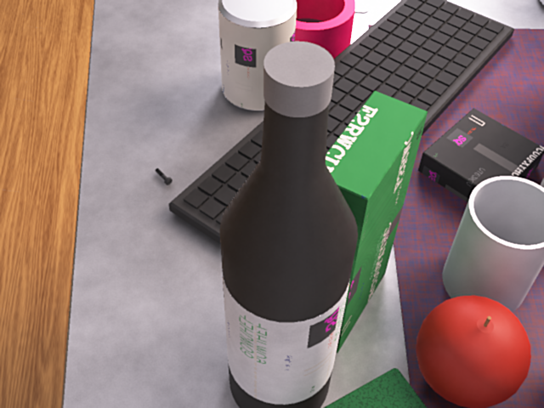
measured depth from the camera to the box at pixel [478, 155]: 0.638 meters
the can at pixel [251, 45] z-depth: 0.643 meters
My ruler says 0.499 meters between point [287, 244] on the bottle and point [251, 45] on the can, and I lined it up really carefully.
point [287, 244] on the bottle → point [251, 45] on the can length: 0.499 meters
